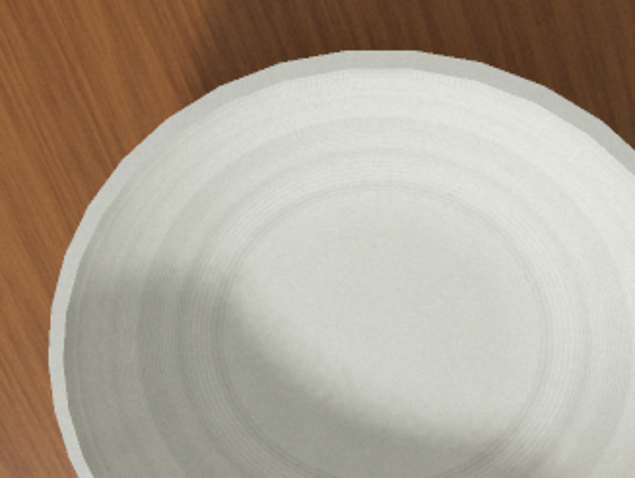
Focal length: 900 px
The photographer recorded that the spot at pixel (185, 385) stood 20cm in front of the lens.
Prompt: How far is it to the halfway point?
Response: 10cm

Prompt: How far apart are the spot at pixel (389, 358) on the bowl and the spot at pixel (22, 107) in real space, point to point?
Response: 9.6cm

